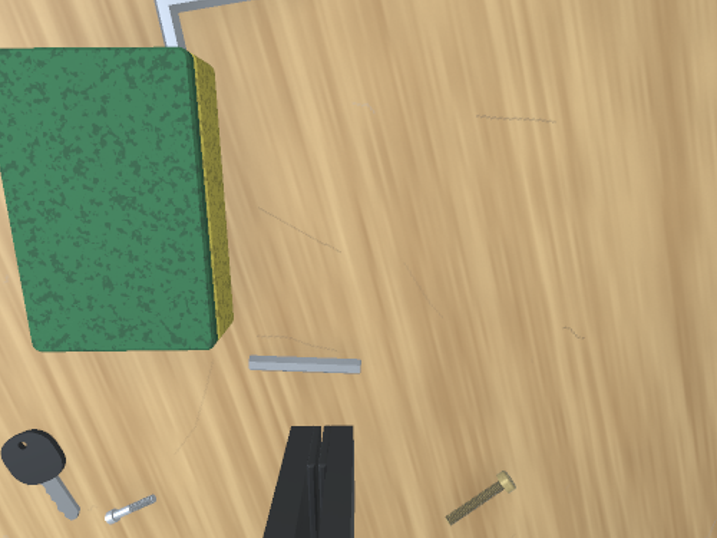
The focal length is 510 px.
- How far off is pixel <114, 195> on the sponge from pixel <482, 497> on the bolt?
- They're about 20.1 cm apart.
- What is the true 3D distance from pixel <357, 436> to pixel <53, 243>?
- Looks like 14.7 cm.
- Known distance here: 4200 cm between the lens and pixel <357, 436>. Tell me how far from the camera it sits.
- I think there's been a mix-up: it looks like 23.1 cm, not 4200 cm.
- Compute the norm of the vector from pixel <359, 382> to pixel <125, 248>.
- Approximately 11.1 cm.
